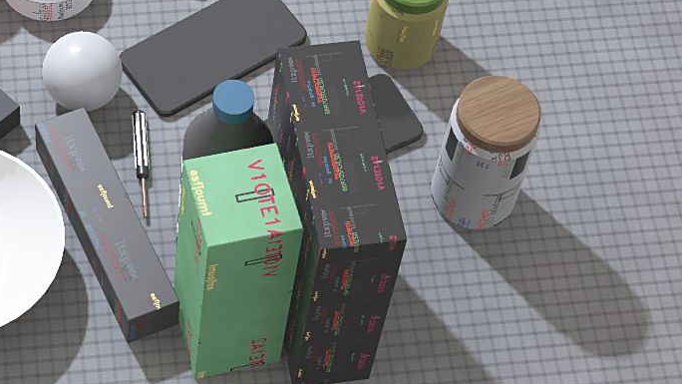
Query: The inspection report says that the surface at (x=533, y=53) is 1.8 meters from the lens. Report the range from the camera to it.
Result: 1.8 meters
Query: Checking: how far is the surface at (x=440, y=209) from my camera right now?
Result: approx. 1.7 meters
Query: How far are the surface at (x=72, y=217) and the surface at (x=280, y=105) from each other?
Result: approx. 0.24 meters
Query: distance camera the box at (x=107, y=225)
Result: approx. 1.62 meters
